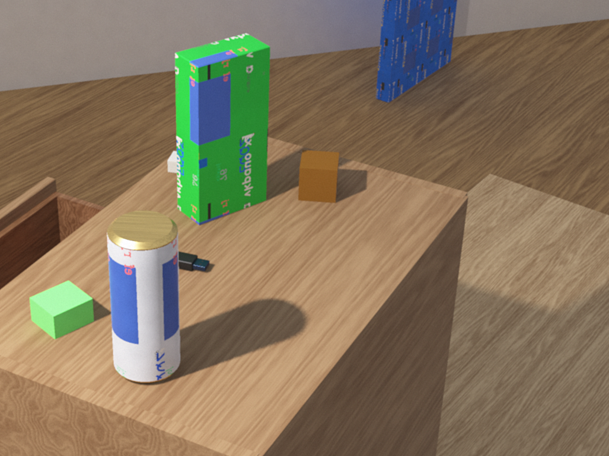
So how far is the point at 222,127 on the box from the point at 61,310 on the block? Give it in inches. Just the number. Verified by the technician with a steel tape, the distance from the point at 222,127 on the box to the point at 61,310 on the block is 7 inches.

7

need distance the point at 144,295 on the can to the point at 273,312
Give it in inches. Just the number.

4.9

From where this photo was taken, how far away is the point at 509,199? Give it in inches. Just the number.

69.3

